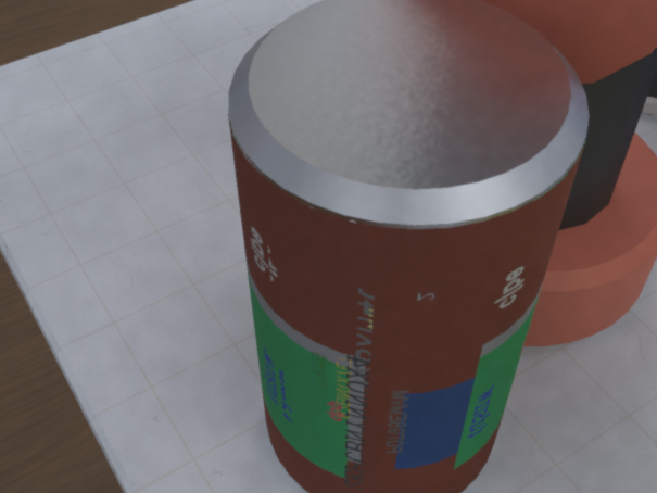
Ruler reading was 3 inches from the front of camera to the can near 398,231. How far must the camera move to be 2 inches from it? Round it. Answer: 1 inch
